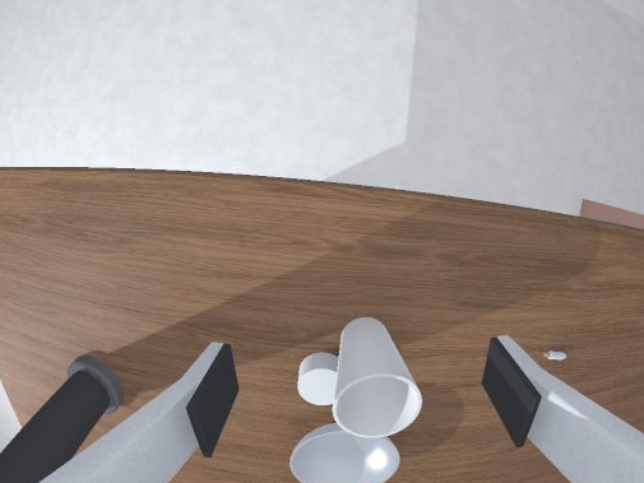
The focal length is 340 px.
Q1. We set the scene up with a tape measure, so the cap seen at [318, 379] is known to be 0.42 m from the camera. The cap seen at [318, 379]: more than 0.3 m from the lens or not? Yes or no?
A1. yes

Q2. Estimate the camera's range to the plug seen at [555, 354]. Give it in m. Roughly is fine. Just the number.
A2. 0.44

